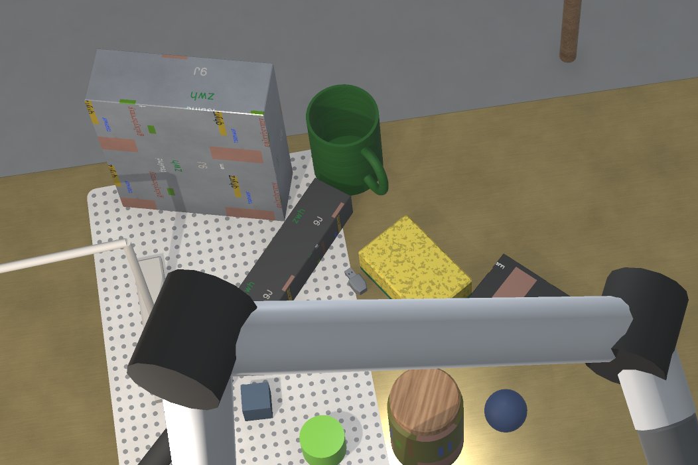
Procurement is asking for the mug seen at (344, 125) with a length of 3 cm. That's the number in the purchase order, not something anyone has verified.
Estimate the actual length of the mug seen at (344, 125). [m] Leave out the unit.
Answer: 0.12
